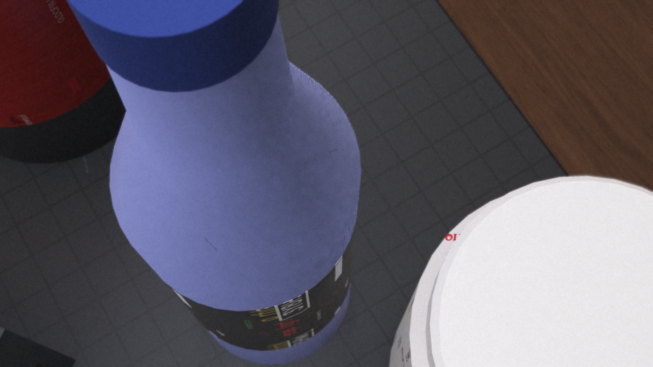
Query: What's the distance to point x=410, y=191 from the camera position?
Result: Approx. 34.6 centimeters.
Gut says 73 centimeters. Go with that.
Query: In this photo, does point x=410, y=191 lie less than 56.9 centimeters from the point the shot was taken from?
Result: Yes.
